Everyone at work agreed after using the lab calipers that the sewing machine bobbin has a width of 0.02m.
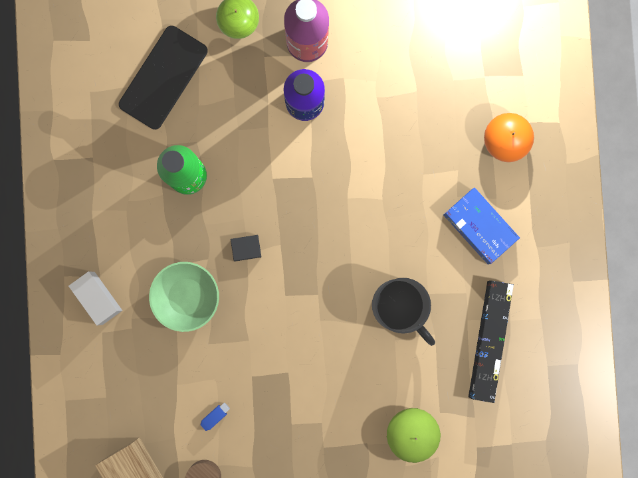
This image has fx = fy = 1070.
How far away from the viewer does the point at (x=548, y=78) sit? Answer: about 1.69m
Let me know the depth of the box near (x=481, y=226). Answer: about 1.64m
